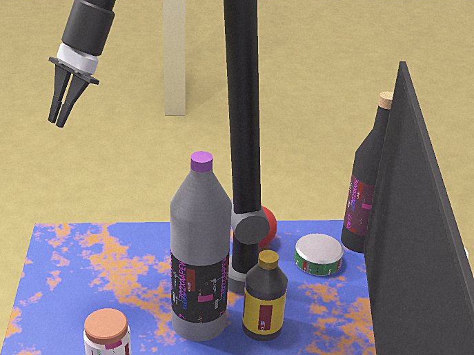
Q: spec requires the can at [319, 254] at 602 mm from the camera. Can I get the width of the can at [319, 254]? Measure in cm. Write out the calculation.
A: Depth ≈ 119.9 cm
Edges: (294, 254), (342, 254)
Size in the image = 342 - 294 = 48 px
Focal length ≈ 680 px
Real size = depth × size in the image / focal length = 119.9 × 48 / 680 = 8.5 cm
